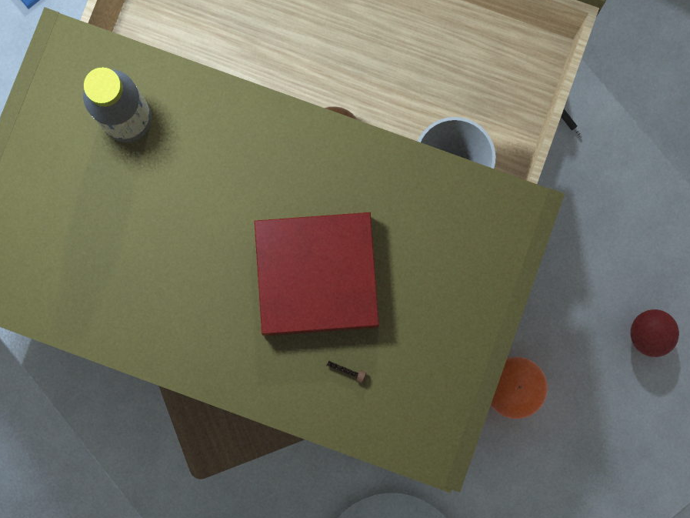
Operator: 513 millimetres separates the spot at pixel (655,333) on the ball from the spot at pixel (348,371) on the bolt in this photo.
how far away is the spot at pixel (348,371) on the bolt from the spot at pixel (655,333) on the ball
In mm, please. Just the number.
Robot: 513
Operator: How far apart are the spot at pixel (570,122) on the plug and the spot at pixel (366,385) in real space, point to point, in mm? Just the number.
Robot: 579
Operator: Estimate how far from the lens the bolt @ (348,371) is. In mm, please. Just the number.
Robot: 1201
